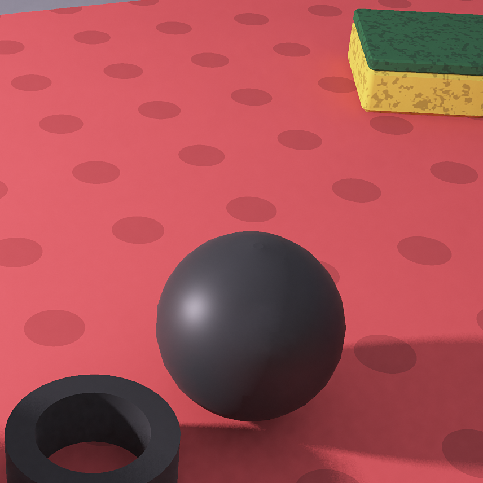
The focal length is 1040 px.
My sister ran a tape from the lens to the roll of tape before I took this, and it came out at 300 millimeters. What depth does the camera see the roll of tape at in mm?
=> 300
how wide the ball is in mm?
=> 54
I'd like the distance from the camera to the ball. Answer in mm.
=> 280
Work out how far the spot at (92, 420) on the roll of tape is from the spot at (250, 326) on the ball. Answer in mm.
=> 56
